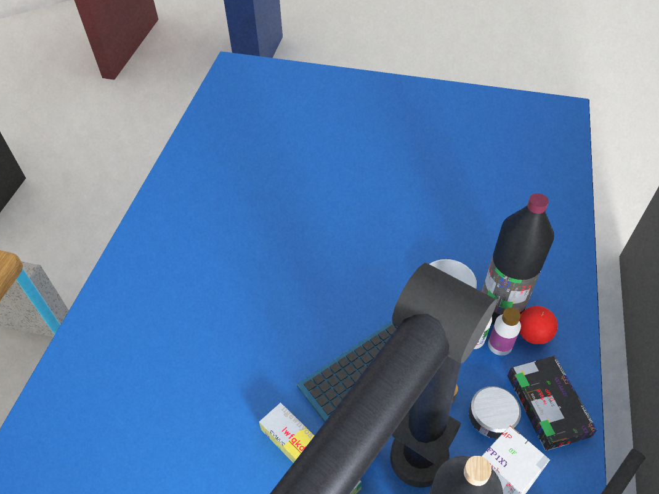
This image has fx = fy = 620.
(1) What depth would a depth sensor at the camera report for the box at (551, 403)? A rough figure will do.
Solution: Roughly 107 cm from the viewpoint.
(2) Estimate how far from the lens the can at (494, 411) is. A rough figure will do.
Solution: The can at (494, 411) sits about 106 cm away.
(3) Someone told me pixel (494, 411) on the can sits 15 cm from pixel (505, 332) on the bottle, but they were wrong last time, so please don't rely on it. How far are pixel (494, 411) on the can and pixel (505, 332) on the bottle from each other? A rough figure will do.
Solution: Roughly 14 cm.
